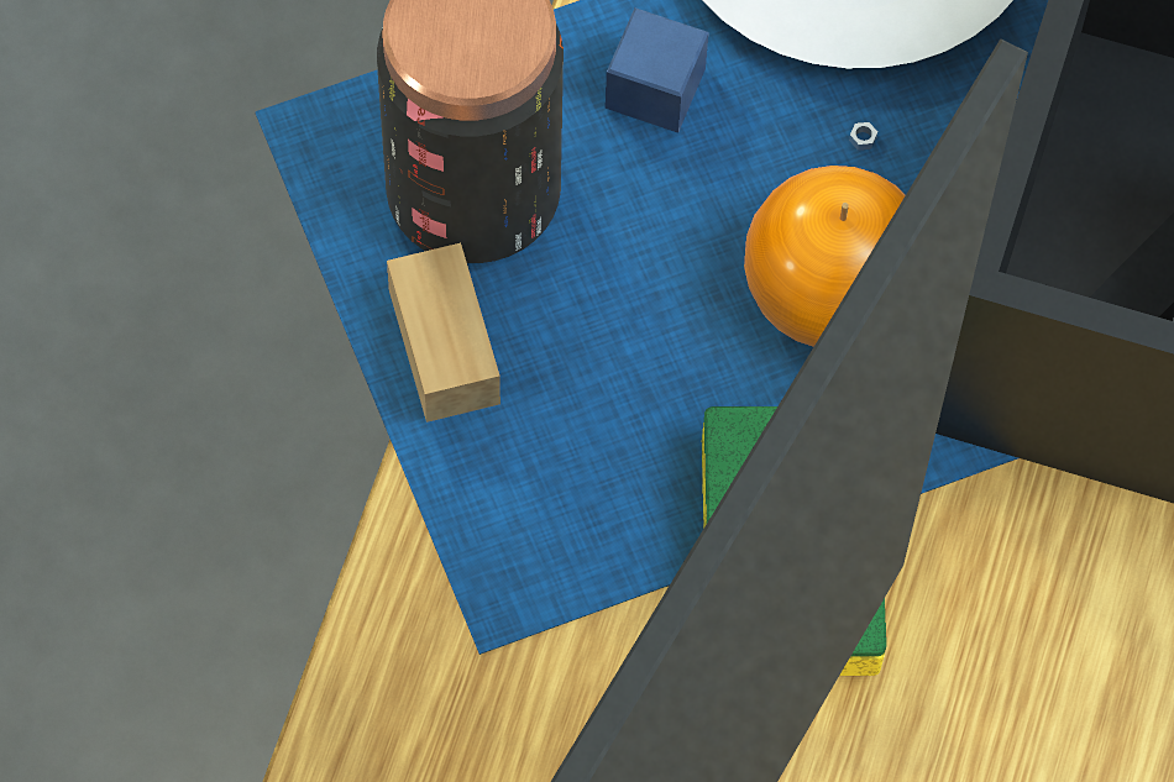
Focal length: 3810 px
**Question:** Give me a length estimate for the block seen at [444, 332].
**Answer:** 0.06 m

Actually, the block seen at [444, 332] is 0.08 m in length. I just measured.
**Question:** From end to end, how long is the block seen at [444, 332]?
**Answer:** 0.08 m

